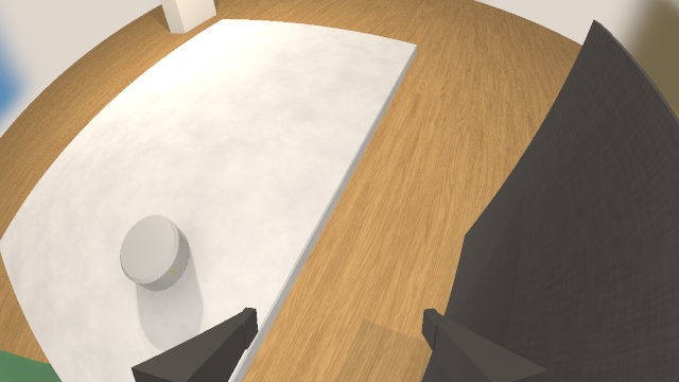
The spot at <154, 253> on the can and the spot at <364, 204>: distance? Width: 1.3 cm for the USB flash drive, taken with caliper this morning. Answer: about 96.4 cm
